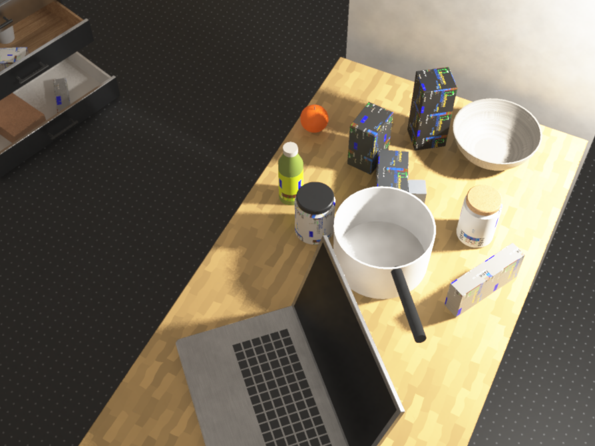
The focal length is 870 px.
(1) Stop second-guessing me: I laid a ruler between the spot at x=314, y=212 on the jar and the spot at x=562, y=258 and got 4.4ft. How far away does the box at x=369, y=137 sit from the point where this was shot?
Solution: About 6.4ft
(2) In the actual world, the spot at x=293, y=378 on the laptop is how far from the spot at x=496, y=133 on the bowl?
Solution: About 2.7ft
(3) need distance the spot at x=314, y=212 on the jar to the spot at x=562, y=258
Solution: 4.4ft
